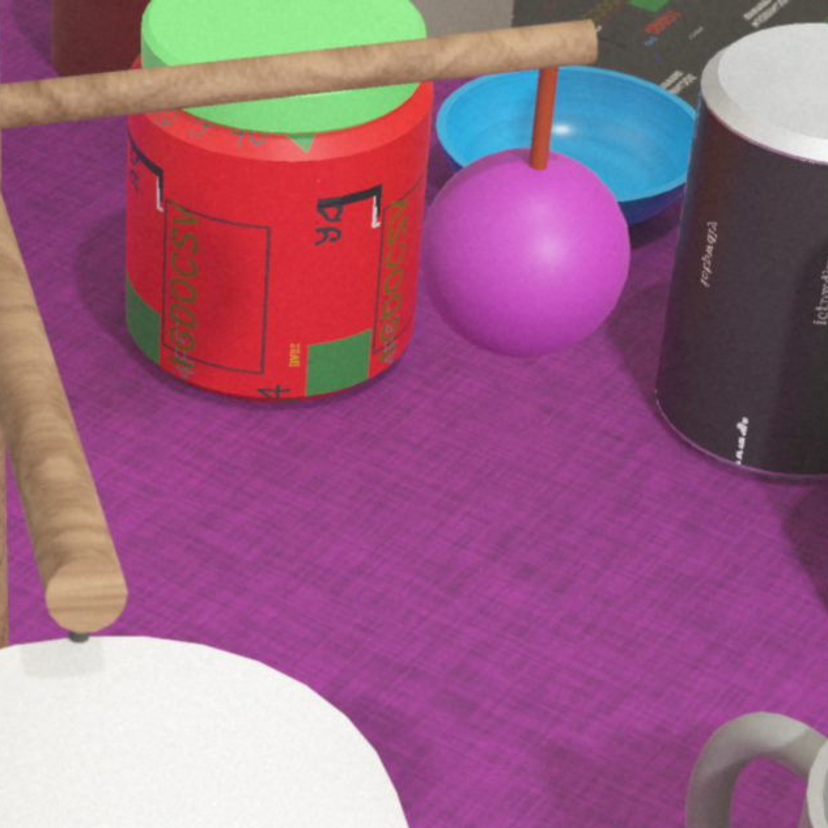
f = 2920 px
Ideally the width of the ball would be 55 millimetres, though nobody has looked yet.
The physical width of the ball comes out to 42 millimetres.
